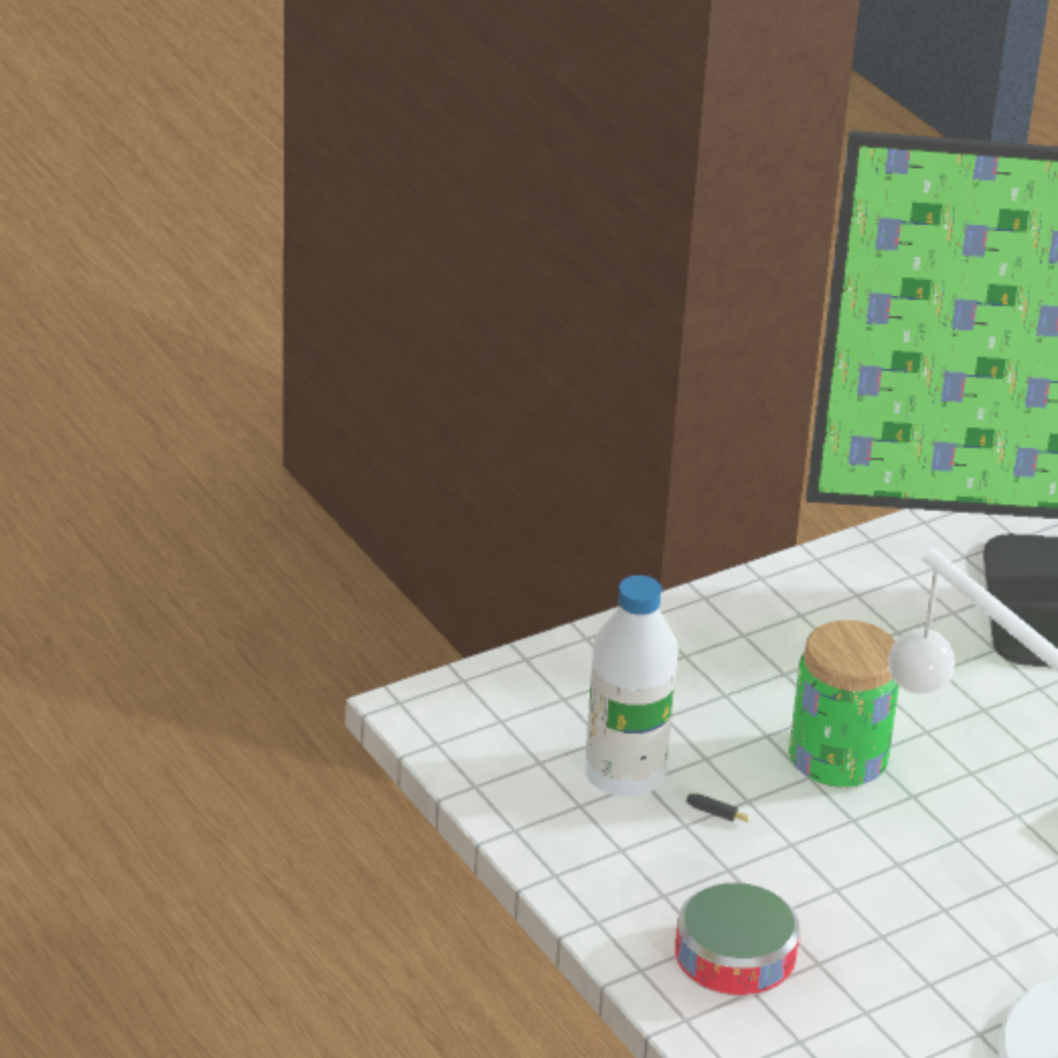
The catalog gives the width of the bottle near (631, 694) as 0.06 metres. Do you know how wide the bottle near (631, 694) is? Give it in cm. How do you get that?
True span = 6.0 cm, as given
So the width is 6.0 cm.
